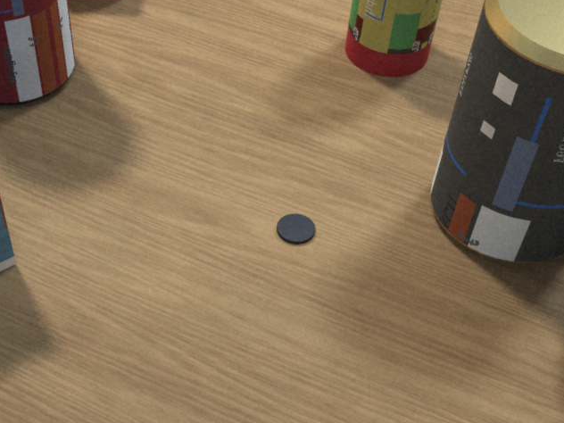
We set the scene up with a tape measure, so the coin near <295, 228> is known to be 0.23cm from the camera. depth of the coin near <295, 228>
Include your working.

0.23cm can't be right, so I'll go by the picture.
Real size ~ 1.7 cm
Edges: (277, 228), (314, 228)
Size in pixels = 314 - 277 = 37 px
Focal length ~ 910 px
Depth = focal length * real size / size in pixels = 910 * 1.7 / 37 = 41.8 cm
